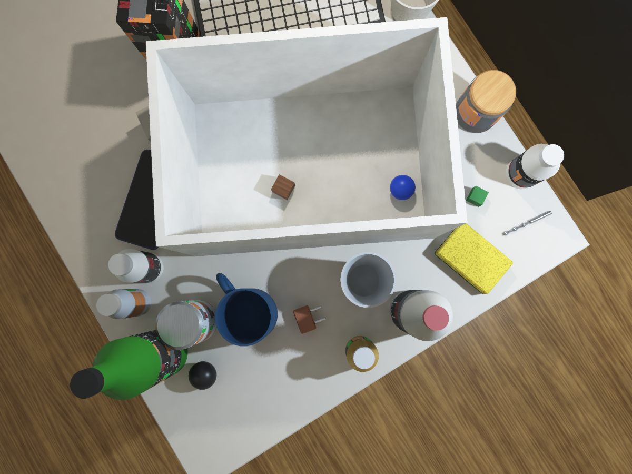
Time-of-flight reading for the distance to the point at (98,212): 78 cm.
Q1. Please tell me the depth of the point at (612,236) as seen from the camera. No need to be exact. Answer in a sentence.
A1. The depth is 129 cm.

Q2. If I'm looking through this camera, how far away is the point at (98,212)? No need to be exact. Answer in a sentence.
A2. The camera is 78 cm from the point at (98,212).

